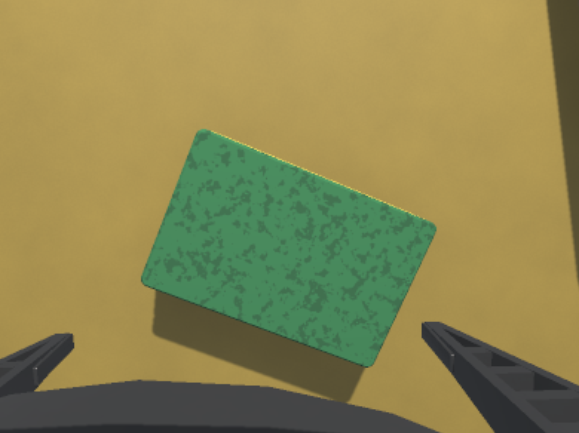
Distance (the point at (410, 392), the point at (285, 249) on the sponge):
0.11 meters
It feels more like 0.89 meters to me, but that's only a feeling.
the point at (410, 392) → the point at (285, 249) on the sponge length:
0.11 meters
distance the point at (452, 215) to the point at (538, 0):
0.1 meters
